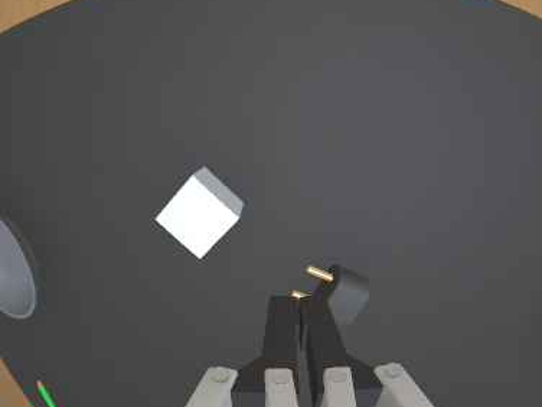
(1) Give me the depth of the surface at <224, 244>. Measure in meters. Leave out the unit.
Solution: 0.176
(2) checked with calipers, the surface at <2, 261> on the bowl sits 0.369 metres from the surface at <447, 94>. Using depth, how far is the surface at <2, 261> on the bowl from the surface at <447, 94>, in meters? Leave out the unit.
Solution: 0.369
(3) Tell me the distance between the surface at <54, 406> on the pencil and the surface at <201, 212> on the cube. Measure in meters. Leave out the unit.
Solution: 0.349
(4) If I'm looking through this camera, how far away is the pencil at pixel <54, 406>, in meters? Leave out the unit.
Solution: 0.226
